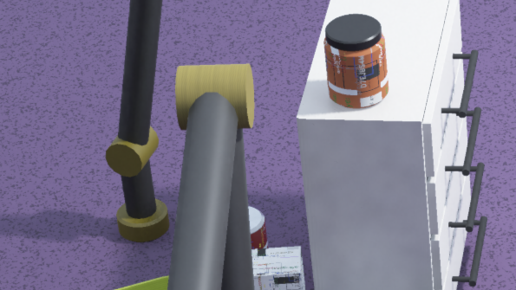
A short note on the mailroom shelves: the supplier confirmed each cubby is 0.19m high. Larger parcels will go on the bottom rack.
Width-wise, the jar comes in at 0.08m.
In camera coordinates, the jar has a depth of 3.47m.
